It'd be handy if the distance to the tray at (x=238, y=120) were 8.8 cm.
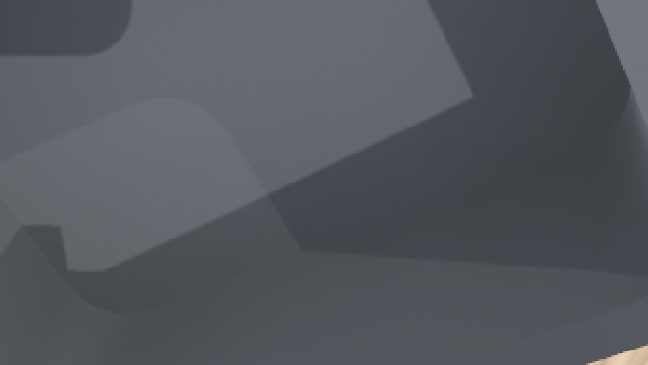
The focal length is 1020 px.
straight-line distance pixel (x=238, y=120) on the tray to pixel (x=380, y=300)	3.7 cm
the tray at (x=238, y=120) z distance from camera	16.4 cm
